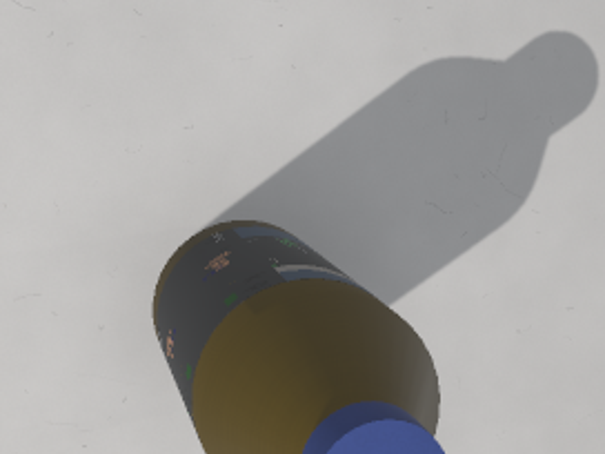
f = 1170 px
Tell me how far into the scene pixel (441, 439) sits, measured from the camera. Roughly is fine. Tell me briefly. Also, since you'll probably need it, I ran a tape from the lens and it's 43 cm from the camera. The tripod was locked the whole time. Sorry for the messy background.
It's 43 cm away.
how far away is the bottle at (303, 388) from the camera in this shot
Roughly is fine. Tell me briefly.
Depth: 26 cm.
